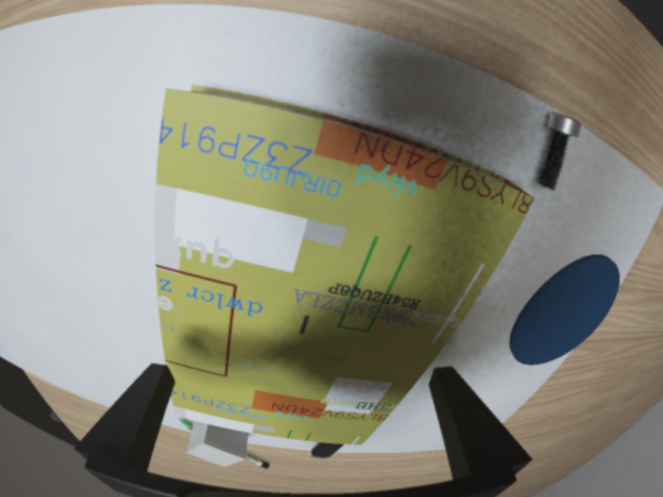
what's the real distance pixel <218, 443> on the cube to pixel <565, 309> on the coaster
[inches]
About 10.1 inches.
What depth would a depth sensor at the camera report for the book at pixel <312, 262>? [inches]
About 4.5 inches.
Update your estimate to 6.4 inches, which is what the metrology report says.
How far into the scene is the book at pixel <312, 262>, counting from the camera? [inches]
6.4 inches.
